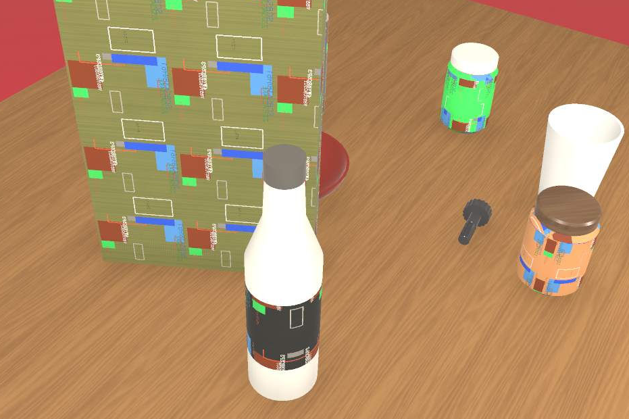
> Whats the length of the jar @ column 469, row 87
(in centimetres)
10.8
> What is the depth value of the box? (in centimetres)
66
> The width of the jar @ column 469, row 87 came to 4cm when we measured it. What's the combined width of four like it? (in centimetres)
16
